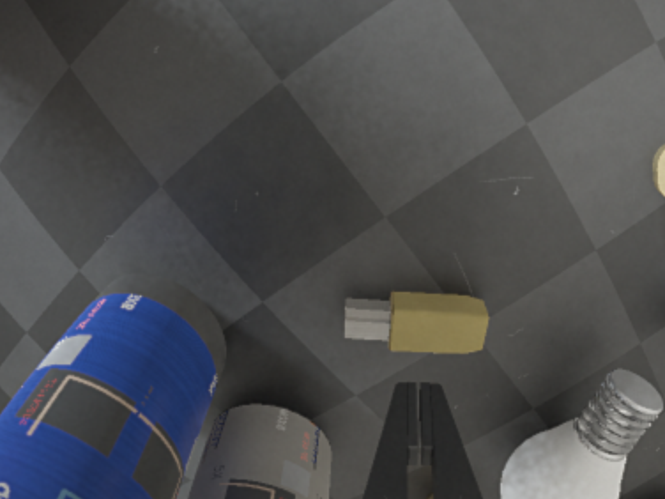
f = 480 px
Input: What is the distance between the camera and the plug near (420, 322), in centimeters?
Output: About 14.9 cm
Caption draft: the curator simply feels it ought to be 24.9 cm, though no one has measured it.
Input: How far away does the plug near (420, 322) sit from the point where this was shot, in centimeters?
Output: About 14.9 cm
